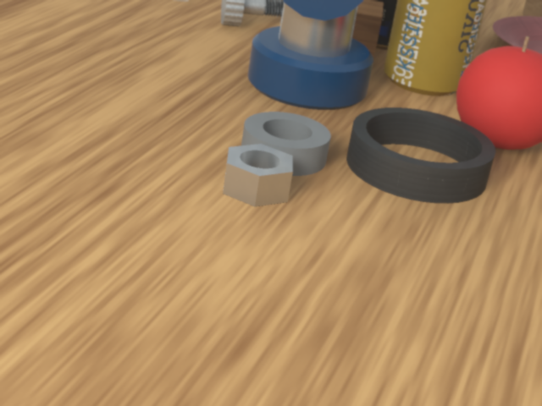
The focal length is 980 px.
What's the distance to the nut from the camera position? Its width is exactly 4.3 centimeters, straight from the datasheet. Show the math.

Real size = 4.3 cm (given)
Edges: (225, 171), (291, 179)
Apparent size = √((291 - 225)² + (179 - 171)²) = 66 px
Depth = focal length · real size / apparent size = 980 · 4.3 / 66 = 63.8 cm
